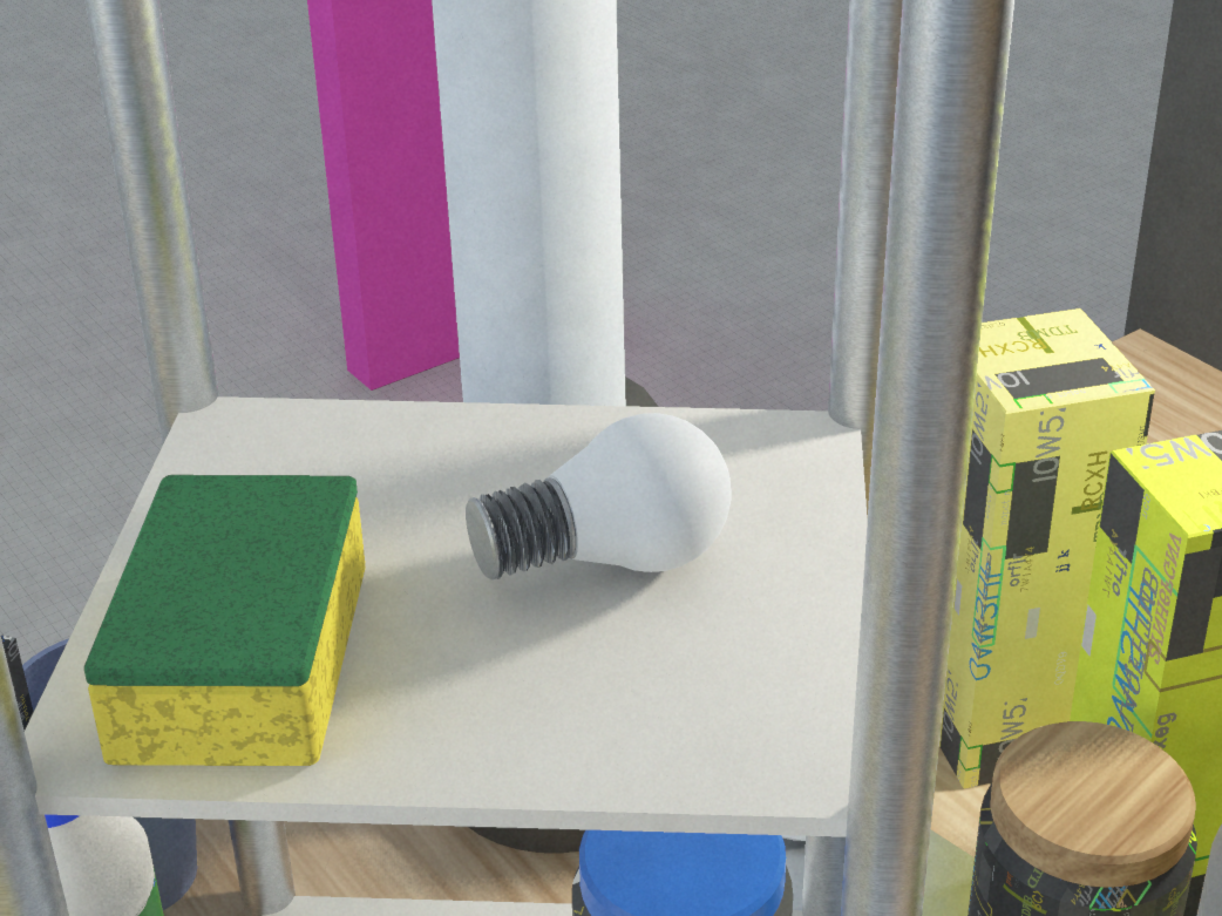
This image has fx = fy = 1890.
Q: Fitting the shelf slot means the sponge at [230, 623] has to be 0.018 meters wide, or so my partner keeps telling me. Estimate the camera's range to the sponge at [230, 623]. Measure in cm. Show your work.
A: Real size ≈ 7.1 cm
Edge pixels: (103, 620), (352, 620)
Size in the image = 352 − 103 = 249 px
Distance from the camera = focal length × real size ÷ size in the image = 1890 × 7.1 ÷ 249 = 53.9 cm
